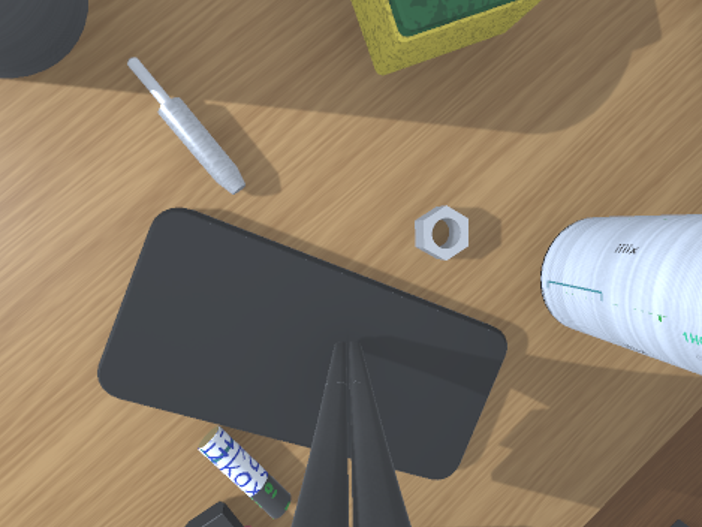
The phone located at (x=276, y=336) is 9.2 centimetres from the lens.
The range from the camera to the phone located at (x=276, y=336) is 9.2 centimetres.
